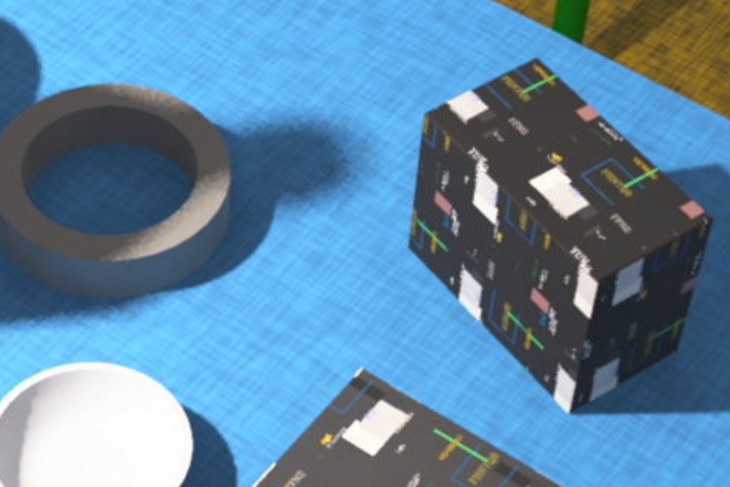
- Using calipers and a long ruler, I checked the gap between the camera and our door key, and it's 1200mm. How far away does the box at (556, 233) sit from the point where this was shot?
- About 861mm.
